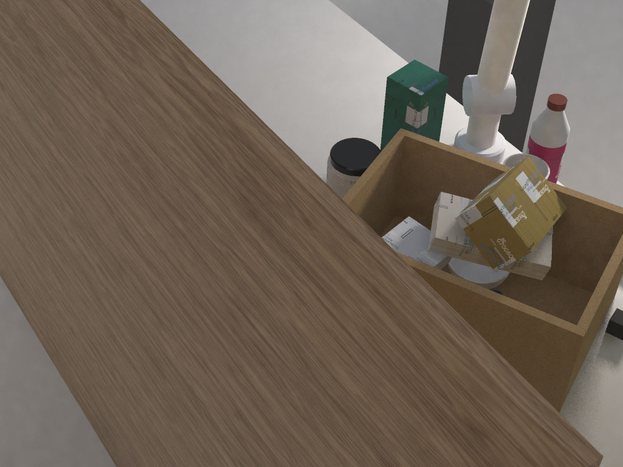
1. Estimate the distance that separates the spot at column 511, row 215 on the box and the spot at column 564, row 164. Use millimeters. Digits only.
1990
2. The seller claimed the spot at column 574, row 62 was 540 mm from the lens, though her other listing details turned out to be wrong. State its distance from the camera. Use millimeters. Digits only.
3659
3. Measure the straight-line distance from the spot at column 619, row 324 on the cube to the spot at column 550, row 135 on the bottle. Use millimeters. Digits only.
329
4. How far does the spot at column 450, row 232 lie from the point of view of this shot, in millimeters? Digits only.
1383
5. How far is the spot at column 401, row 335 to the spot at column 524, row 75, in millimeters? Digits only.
2255
